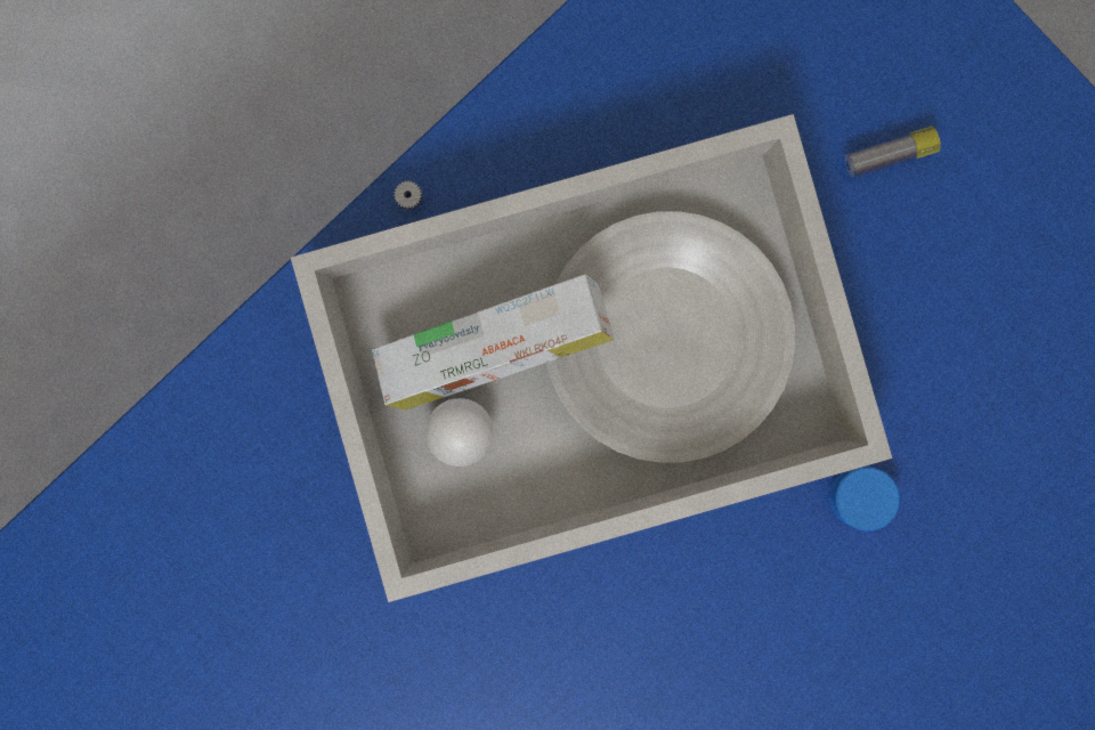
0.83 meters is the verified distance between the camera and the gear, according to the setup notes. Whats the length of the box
0.156 meters
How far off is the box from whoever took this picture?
0.78 meters
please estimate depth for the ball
0.792 meters
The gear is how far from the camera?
0.83 meters
